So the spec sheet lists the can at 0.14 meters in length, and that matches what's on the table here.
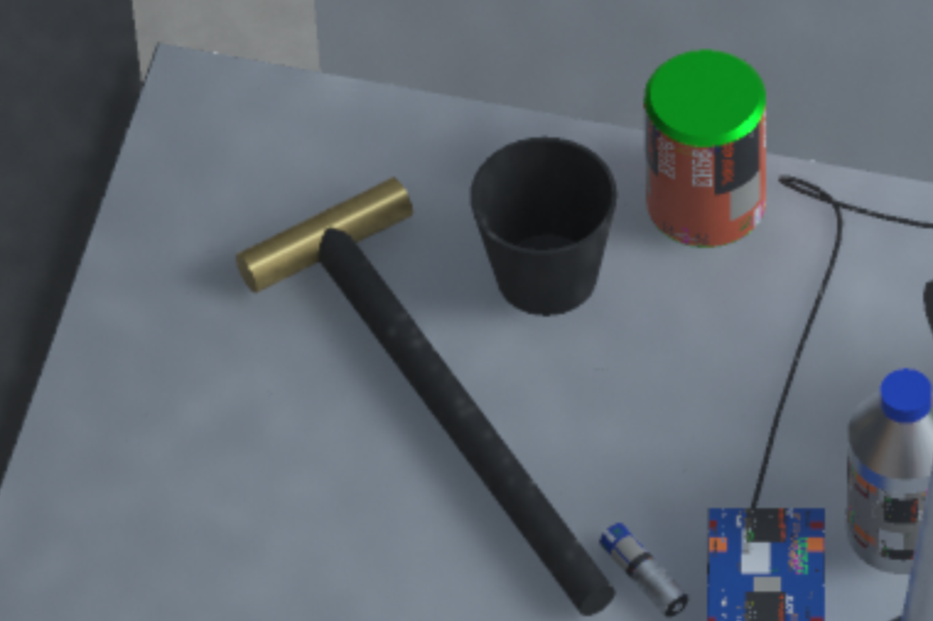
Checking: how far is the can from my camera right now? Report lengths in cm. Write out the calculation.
Real size ≈ 14.0 cm (from the question)
Edge pixels: (704, 50), (704, 246)
Size in pixels = 246 − 50 = 196 px
Focal length ≈ 6840 px
Depth = focal length × real size / size in pixels = 6840 × 14.0 / 196 = 488.6 cm
